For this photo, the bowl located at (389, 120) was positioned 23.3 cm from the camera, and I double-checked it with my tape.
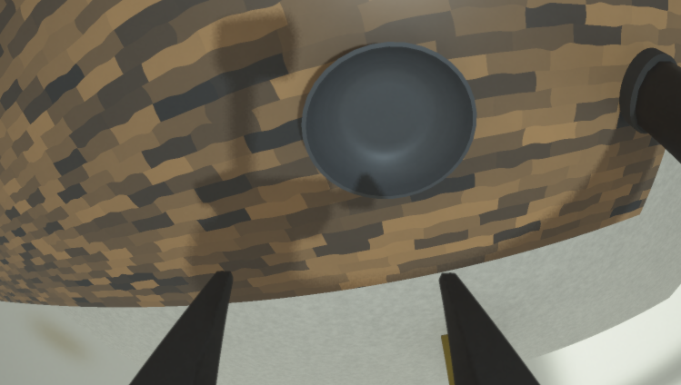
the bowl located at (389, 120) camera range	23.3 cm.
